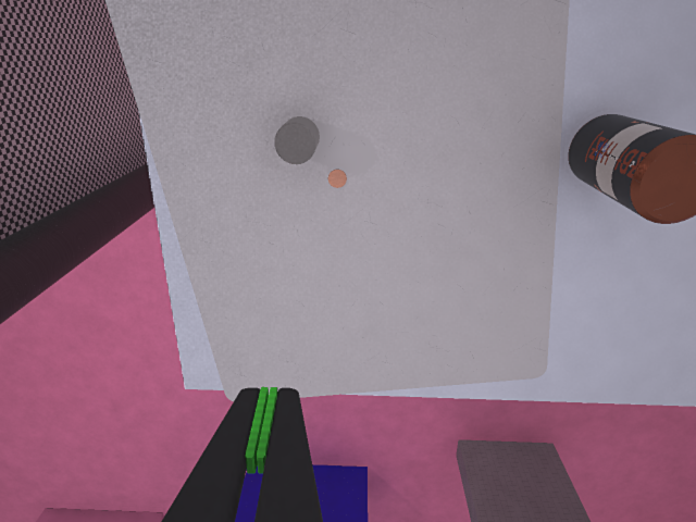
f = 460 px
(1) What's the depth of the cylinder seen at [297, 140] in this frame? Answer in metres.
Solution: About 0.406 metres
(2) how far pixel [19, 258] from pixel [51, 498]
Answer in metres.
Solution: About 1.71 metres
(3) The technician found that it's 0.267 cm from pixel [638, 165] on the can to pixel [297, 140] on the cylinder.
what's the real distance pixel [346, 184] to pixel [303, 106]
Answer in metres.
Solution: About 0.085 metres
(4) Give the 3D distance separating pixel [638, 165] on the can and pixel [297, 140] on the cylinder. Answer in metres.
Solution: It looks closer to 0.267 metres, so I'd double-check that 0.267 cm.
